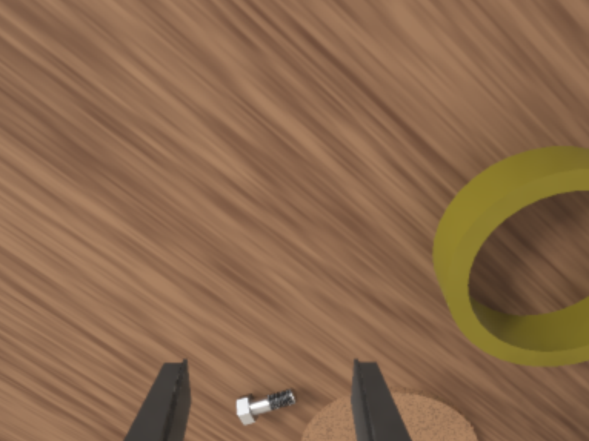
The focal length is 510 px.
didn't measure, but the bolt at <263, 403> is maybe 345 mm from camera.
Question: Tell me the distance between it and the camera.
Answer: 261 mm

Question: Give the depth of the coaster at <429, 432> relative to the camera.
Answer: 275 mm

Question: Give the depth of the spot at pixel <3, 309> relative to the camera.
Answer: 247 mm

